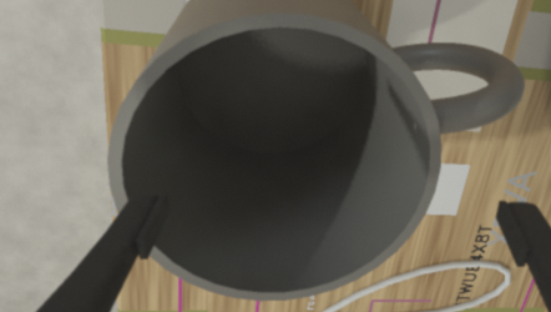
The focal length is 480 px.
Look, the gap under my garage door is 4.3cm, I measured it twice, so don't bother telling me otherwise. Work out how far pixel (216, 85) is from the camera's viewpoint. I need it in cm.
18.9
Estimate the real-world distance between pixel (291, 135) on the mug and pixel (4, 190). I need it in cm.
106.5
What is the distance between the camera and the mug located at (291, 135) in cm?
20
